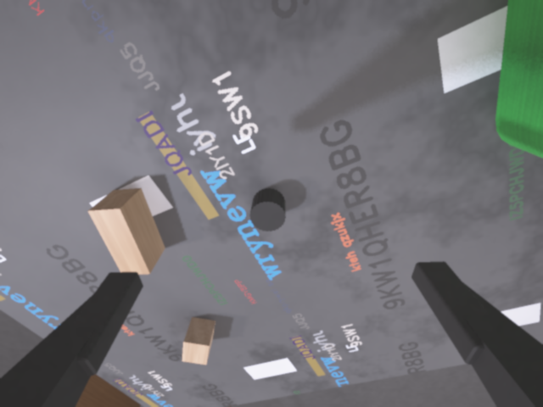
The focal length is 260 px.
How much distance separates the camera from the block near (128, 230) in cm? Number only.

16.4

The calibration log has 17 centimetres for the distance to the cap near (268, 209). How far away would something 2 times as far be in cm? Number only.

34

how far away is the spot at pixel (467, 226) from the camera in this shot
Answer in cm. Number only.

19.4

